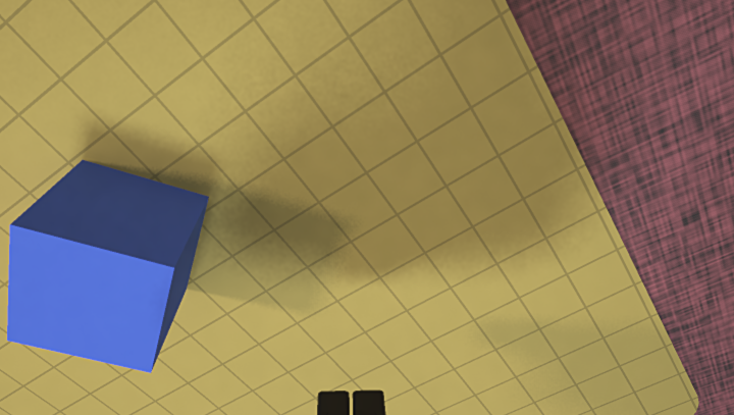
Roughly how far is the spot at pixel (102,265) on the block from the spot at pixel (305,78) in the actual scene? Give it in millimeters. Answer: 70 millimeters
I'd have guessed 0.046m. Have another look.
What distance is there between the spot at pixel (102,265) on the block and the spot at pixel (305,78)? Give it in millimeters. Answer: 70 millimeters
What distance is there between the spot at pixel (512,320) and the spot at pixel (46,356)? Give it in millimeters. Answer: 171 millimeters
